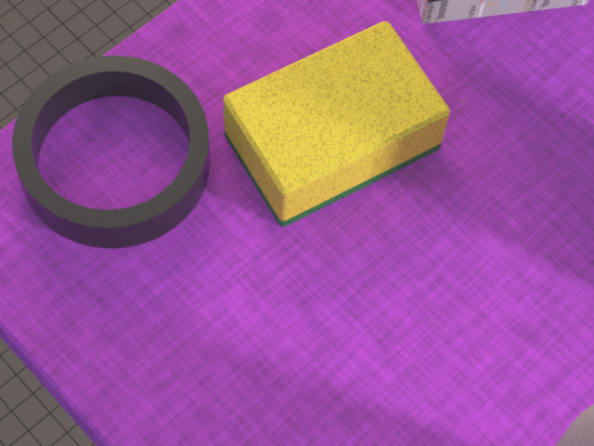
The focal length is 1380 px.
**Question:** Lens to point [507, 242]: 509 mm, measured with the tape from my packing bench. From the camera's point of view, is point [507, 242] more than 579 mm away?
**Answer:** no

